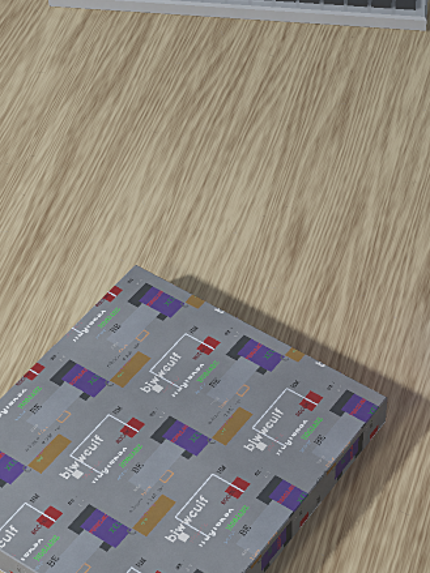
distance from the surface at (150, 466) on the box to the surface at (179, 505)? 1.3 inches
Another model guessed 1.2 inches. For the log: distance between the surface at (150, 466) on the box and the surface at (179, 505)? 1.3 inches
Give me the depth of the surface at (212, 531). 35.7 inches
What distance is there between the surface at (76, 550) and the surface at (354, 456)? 7.3 inches
